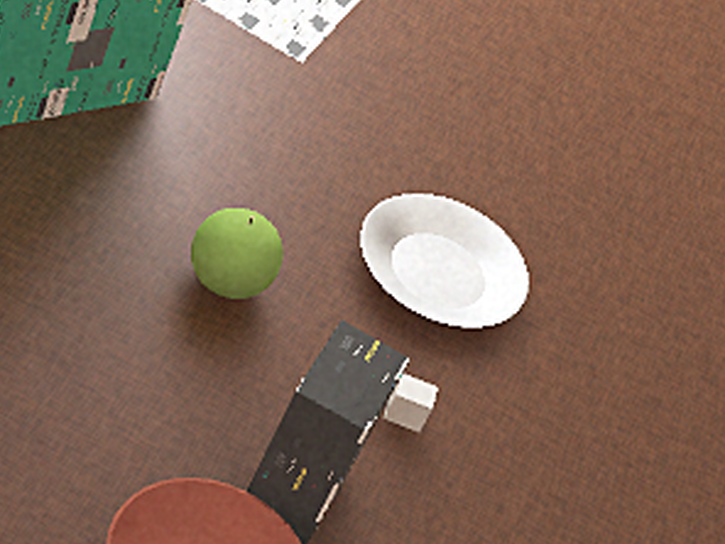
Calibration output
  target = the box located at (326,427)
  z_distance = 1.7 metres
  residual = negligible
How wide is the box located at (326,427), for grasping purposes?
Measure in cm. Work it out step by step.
Distance ≈ 170.0 cm, as given
Edges: (284, 412), (357, 451)
Span in the image = √((357 - 284)² + (451 - 412)²) = 83 px
Focal length ≈ 2180 px
Real span = distance · span in the image / focal length = 170.0 · 83 / 2180 = 6.5 cm
